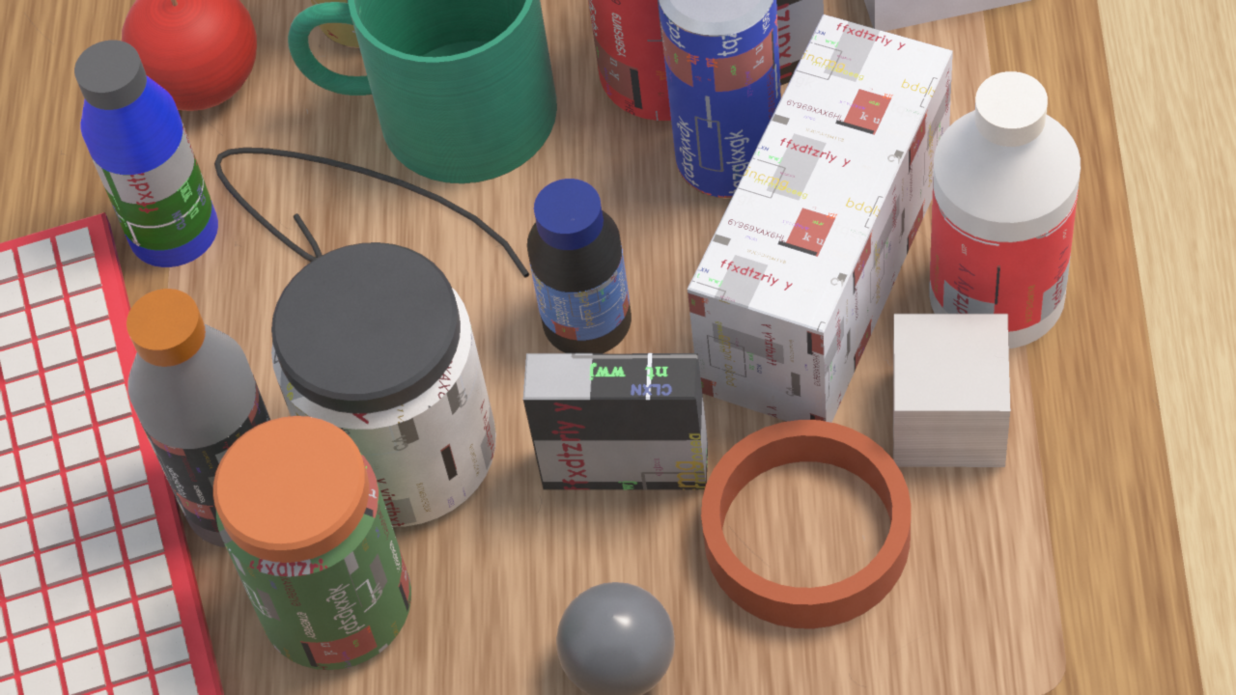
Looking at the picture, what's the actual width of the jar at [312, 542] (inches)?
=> ~2.6 inches.
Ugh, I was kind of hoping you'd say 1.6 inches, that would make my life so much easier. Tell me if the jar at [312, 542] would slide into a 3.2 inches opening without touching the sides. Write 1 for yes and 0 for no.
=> 1
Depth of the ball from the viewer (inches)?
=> ~42.6 inches.
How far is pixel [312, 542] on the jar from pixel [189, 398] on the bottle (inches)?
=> ~3.4 inches.
